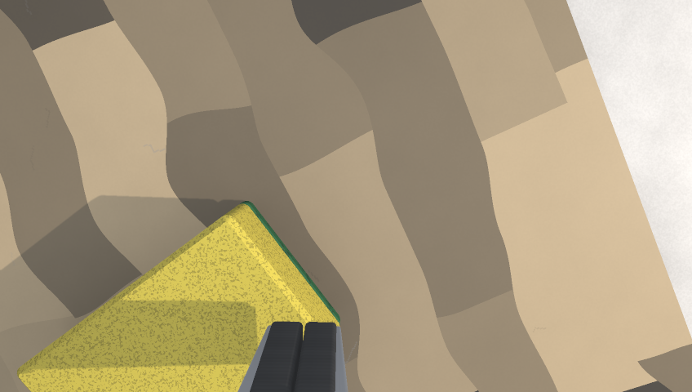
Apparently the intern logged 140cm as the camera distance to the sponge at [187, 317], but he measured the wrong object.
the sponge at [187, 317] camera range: 16cm.
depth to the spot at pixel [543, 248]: 19cm.
